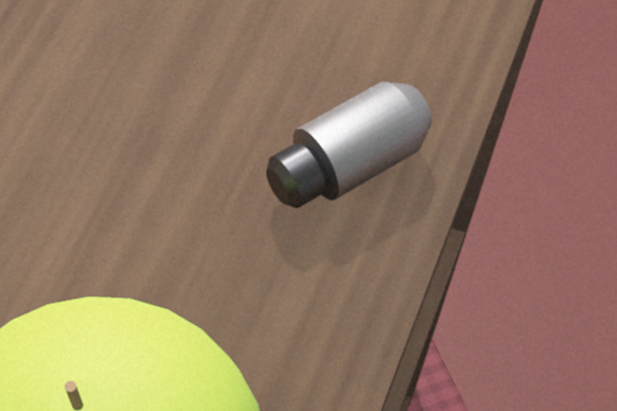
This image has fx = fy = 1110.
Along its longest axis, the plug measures 5.3 centimeters.
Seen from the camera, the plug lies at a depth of 32.5 centimeters.
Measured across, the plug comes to 2.3 centimeters.
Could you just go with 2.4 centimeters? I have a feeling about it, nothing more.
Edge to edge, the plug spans 2.3 centimeters.
